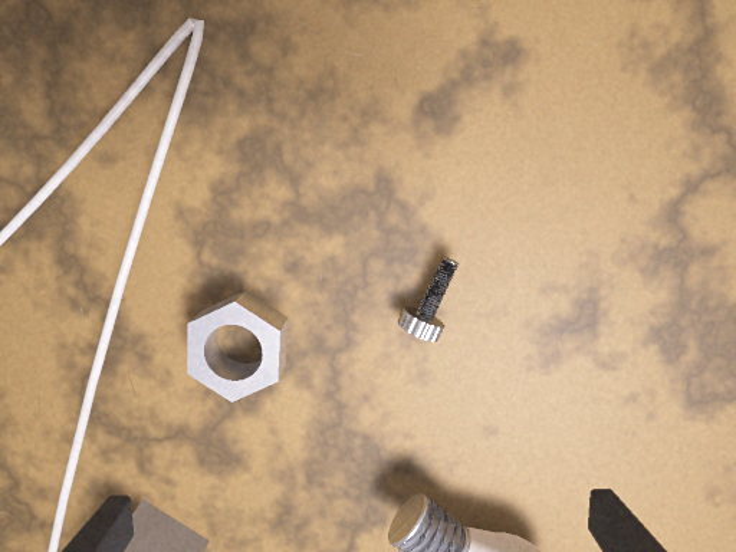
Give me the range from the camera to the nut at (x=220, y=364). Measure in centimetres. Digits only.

26.4

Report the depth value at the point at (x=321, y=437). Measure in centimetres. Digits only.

28.2

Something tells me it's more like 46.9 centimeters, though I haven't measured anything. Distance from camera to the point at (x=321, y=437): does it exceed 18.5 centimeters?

yes

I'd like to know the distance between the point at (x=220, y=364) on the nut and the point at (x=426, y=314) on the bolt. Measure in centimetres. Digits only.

9.2

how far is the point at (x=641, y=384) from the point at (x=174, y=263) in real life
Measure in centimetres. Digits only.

21.4

